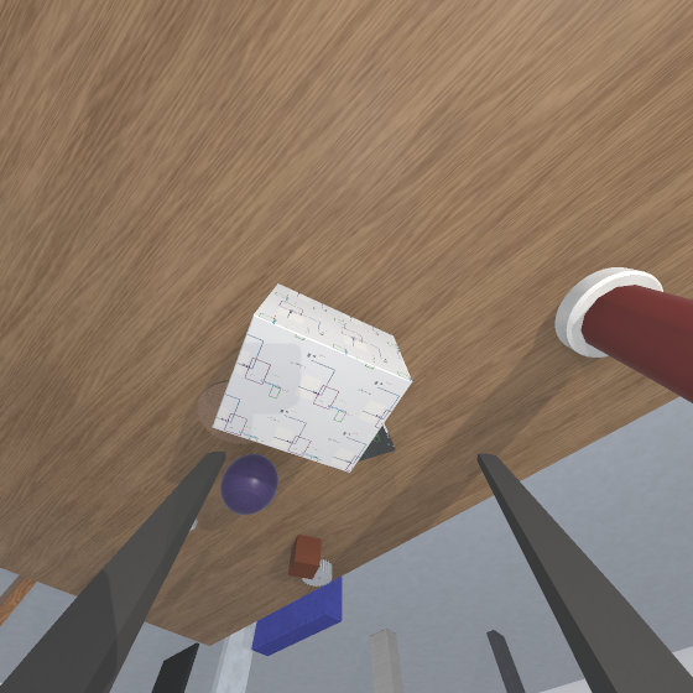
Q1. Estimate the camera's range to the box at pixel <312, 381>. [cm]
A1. 22.2cm

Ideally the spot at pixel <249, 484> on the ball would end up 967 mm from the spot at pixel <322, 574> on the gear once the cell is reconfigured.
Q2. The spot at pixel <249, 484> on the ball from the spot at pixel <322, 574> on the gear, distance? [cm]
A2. 27.4cm

